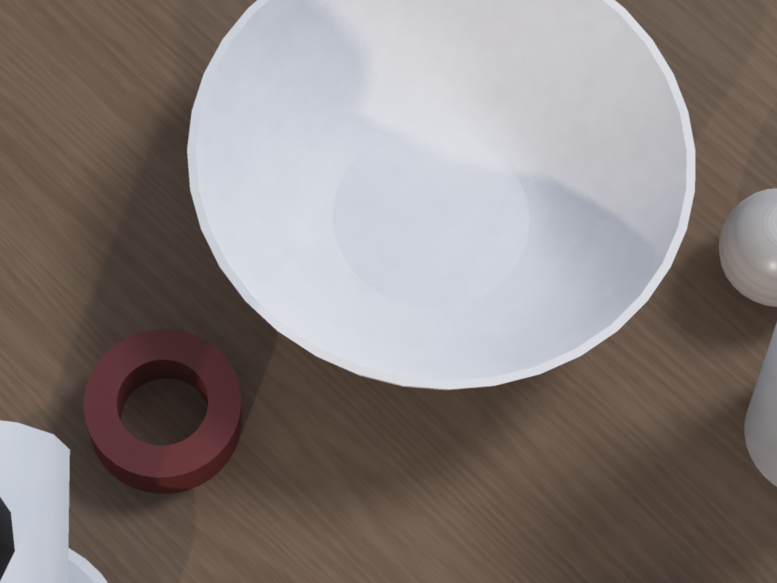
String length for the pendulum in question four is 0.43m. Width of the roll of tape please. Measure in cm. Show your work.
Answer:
Distance from the camera ≈ 70.7 cm
Edges: (87, 425), (240, 397)
Apparent size = √((240 - 87)² + (425 - 397)²) = 156 px
Focal length ≈ 2020 px
True size = distance from the camera · apparent size / focal length = 70.7 · 156 / 2020 = 5.5 cm
